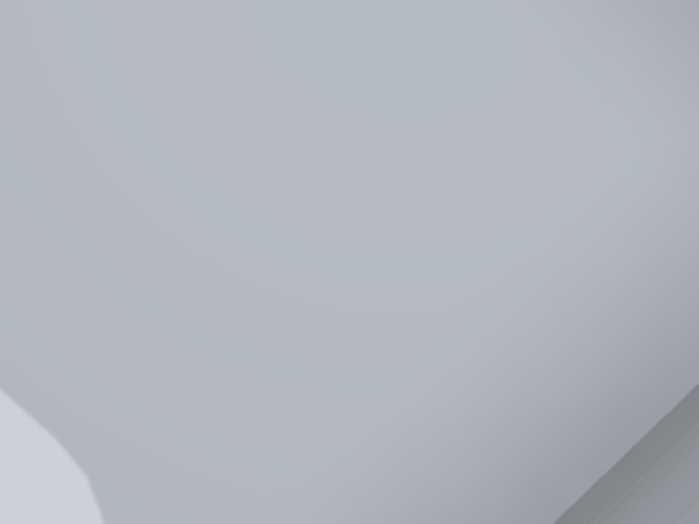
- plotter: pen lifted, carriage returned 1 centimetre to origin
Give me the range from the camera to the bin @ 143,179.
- 27.8 centimetres, roughly.
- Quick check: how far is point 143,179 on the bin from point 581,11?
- I'd say 8.6 centimetres.
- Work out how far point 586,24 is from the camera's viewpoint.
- Roughly 26.9 centimetres from the viewpoint.
